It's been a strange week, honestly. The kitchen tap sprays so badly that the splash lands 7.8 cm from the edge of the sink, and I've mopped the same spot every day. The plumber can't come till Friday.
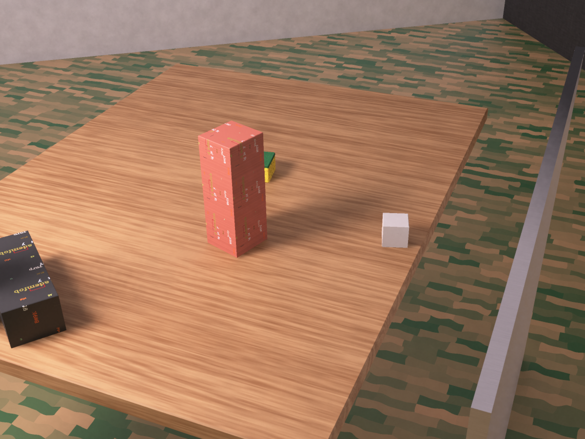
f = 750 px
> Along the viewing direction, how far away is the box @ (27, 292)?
106.3 cm
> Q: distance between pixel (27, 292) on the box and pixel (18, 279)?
3.9 cm
